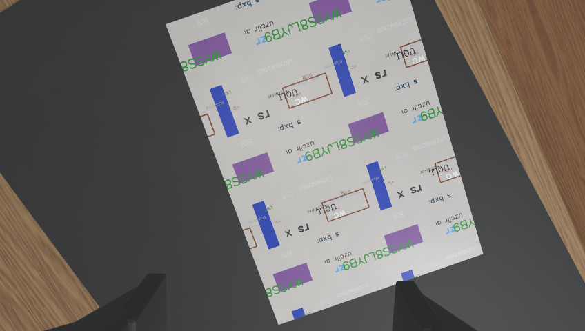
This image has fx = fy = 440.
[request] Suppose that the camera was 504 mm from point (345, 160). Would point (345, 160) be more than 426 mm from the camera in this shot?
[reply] yep
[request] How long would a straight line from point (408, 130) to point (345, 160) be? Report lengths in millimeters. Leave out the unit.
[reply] 81
